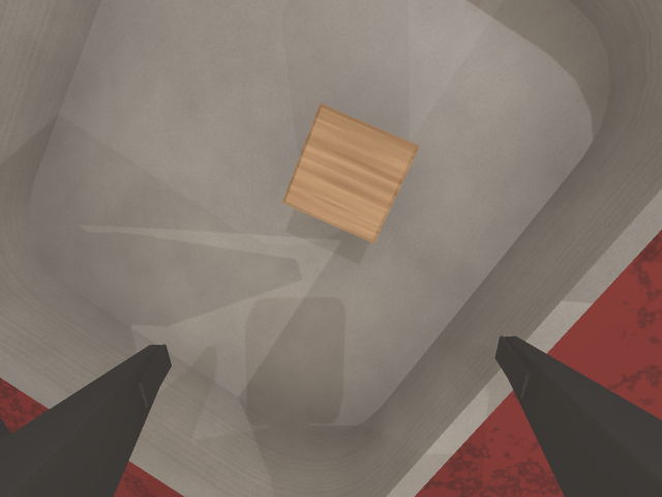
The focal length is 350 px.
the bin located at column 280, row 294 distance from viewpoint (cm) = 16
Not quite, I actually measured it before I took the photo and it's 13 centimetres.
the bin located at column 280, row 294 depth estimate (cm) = 13
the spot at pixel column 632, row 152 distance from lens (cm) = 9
